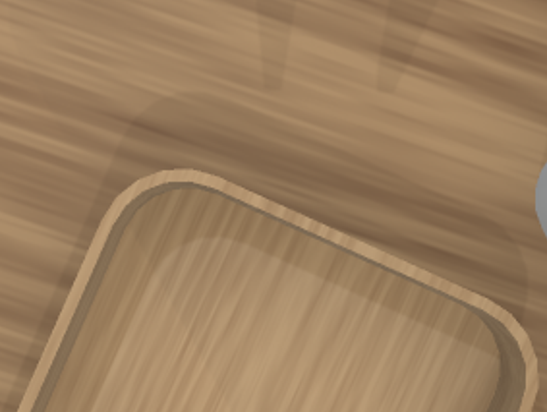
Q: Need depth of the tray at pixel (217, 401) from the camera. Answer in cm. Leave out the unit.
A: 26.4
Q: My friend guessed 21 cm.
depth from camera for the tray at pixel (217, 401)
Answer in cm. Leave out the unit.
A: 26.4
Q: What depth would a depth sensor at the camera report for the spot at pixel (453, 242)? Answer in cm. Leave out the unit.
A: 27.1
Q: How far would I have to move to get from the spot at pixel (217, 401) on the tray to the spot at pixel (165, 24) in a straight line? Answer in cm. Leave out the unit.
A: 11.1
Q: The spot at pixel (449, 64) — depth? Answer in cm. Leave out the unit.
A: 27.4
